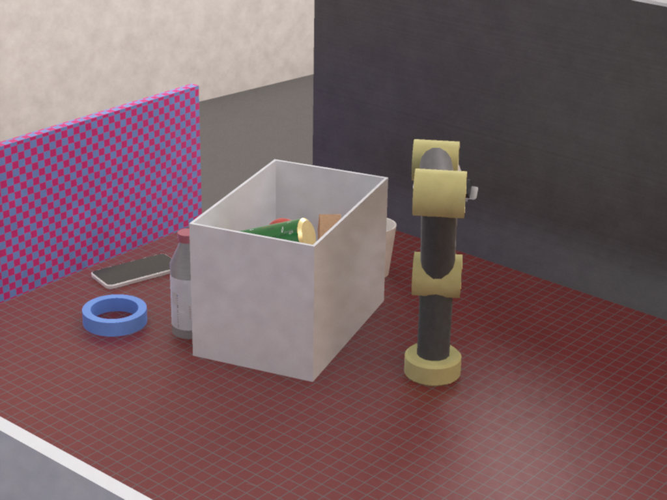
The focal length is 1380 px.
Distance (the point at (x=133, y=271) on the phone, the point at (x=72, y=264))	1.2ft
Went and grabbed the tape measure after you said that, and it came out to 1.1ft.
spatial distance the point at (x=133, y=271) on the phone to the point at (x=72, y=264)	1.1ft
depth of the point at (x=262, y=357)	6.4ft
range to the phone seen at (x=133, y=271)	7.3ft
